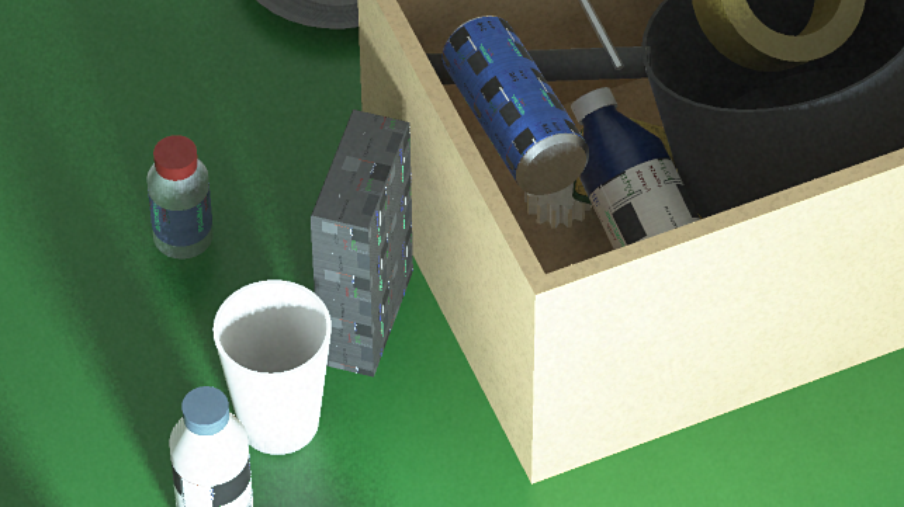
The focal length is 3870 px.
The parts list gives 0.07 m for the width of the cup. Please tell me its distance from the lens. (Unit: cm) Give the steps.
Physical span = 7.0 cm, as given
Edge pixels: (227, 380), (326, 352)
Apparent span = √((326 - 227)² + (380 - 352)²) = 103 px
Depth = focal length · physical span / apparent span = 3870 · 7.0 / 103 = 263.0 cm
